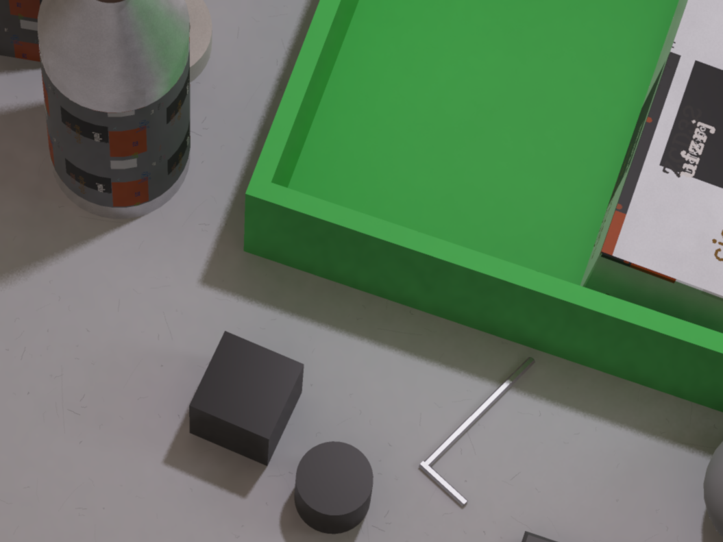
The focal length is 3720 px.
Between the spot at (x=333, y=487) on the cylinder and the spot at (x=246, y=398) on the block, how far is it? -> The direct distance between the spot at (x=246, y=398) on the block and the spot at (x=333, y=487) on the cylinder works out to 0.06 m.
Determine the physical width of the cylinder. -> Width-wise, the cylinder comes in at 0.04 m.
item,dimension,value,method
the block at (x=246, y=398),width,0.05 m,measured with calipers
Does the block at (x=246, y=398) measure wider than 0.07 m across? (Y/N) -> N
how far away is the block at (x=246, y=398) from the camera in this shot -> The scene depth at the block at (x=246, y=398) is 1.84 m.
